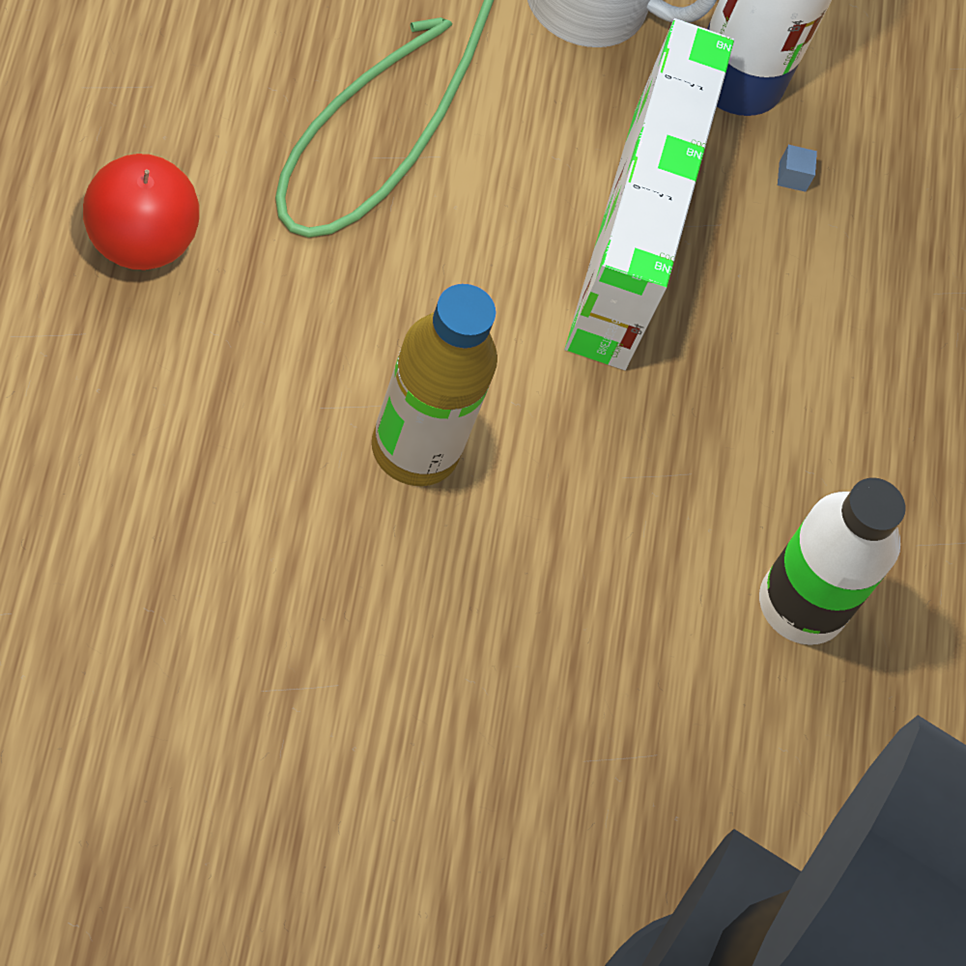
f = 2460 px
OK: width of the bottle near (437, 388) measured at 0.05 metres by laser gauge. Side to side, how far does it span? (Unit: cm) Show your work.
True span = 5.0 cm (from the question)
No estimate is needed, so the answer is 5.0 cm.
